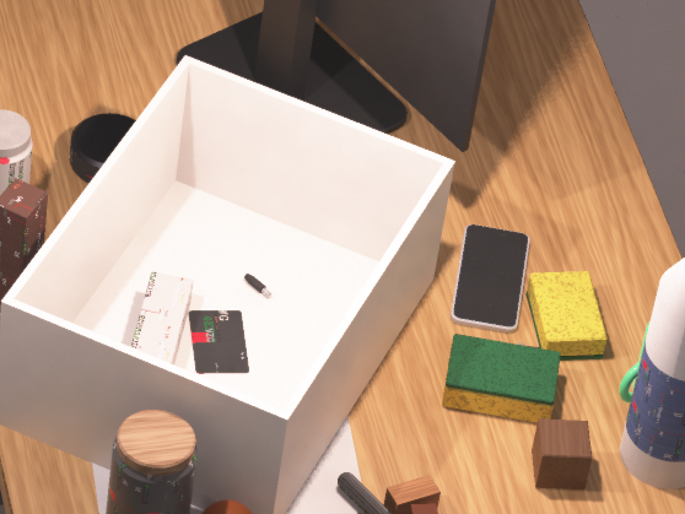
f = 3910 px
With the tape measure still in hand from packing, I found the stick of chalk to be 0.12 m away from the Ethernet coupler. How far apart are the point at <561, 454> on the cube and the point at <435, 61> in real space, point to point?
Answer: 0.4 m
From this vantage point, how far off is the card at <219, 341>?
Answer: Roughly 3.9 m from the viewpoint.
